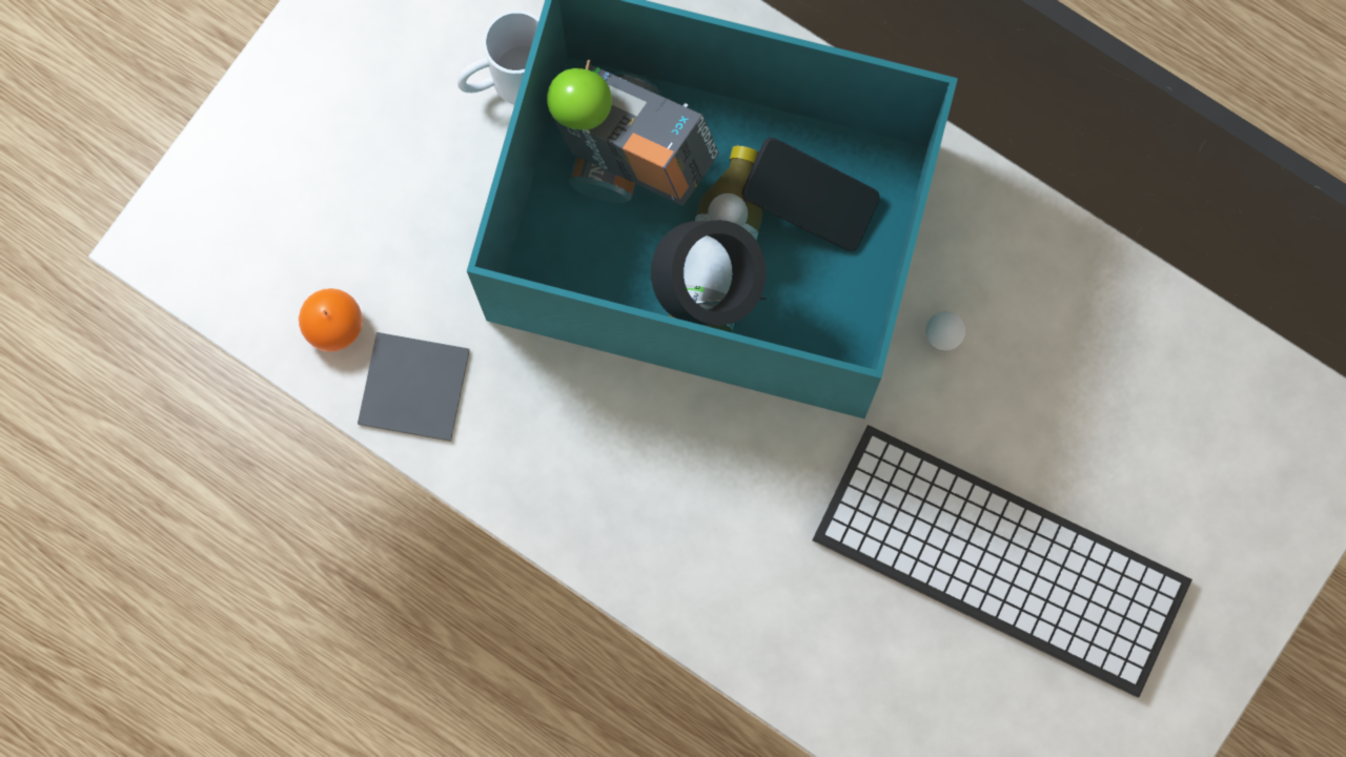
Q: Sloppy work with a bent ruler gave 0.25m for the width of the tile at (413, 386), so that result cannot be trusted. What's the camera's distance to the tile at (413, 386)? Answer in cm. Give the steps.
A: Real span ≈ 9.7 cm
Opposite edges: (367, 377), (460, 395)
Span in the image = √((460 - 367)² + (395 - 377)²) = 95 px
Focal length ≈ 2400 px
Depth = focal length · real span / span in the image = 2400 · 9.7 / 95 = 245.1 cm
